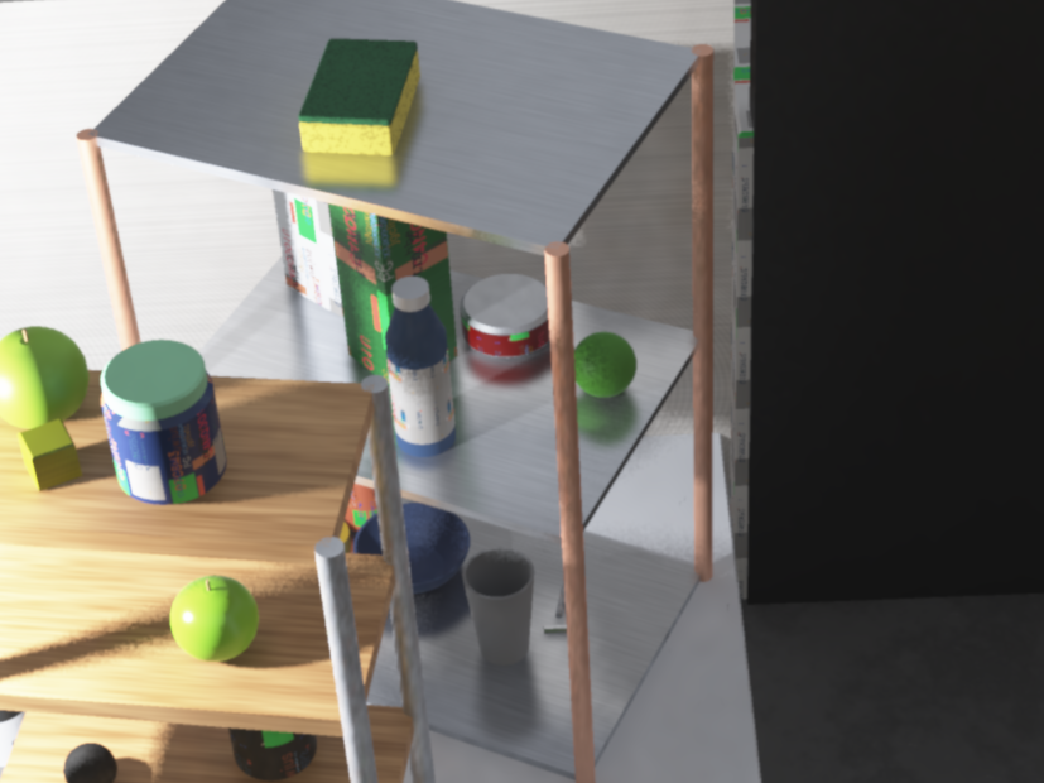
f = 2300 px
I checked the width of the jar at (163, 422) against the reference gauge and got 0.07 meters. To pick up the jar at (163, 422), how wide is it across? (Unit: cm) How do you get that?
True size ≈ 7.0 cm, as given
Answer: 7.0 cm
